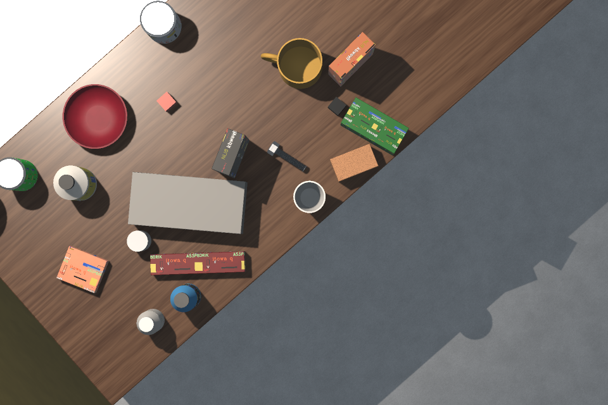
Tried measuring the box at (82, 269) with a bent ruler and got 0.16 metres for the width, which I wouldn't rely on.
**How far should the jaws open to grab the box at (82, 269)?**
0.09 metres

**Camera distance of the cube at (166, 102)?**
2.8 metres

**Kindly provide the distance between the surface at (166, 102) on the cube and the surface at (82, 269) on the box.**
0.39 metres

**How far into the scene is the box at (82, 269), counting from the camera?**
2.79 metres

